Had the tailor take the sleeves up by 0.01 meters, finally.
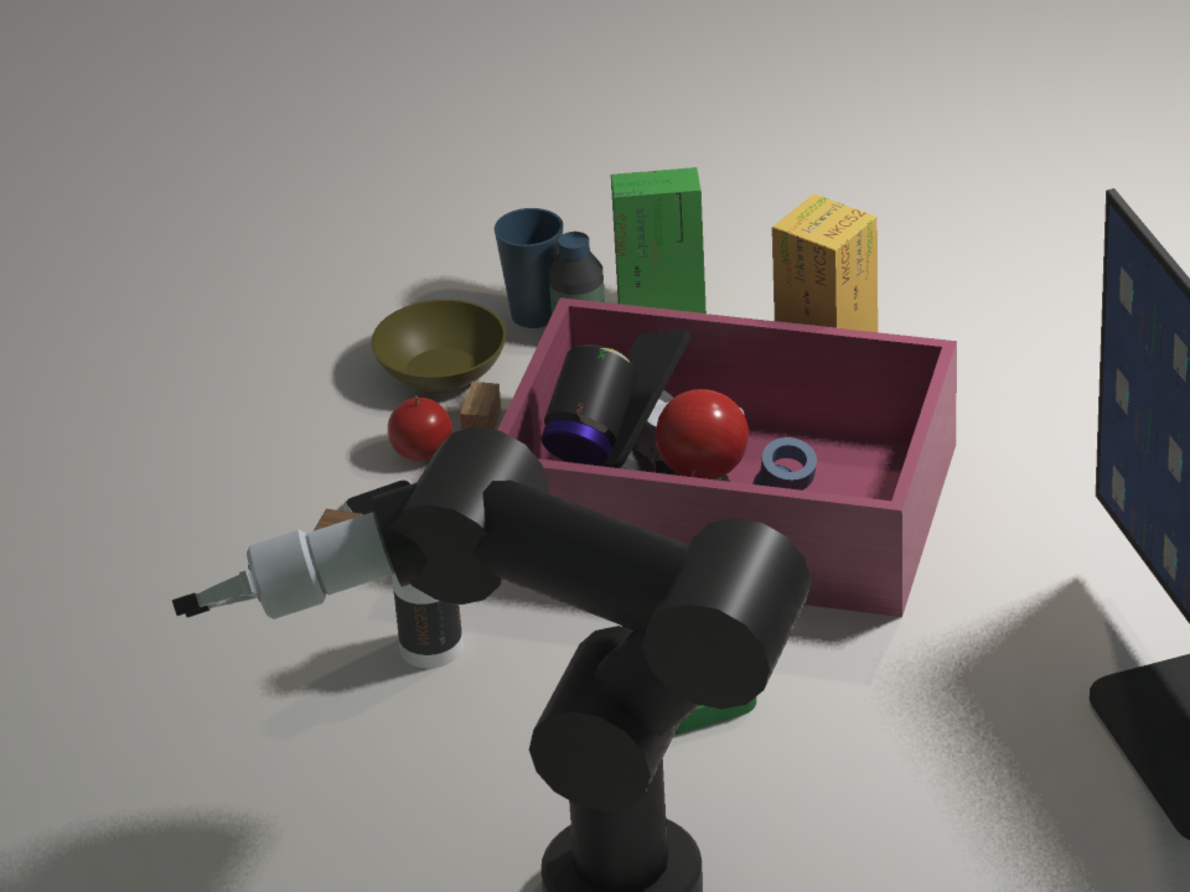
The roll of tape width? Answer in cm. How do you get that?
Depth ≈ 341.5 cm
Edges: (761, 459), (814, 466)
Span in pixels = √((814 - 761)² + (466 - 459)²) = 53 px
Focal length ≈ 3750 px
True span = depth × span in pixels / focal length = 341.5 × 53 / 3750 = 4.8 cm
